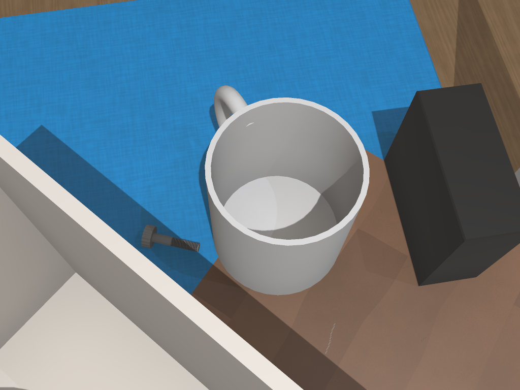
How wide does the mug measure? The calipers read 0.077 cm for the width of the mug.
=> 0.077 cm can't be right. It looks like about 0.077 meters.
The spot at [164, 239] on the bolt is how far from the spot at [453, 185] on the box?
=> 0.176 meters.
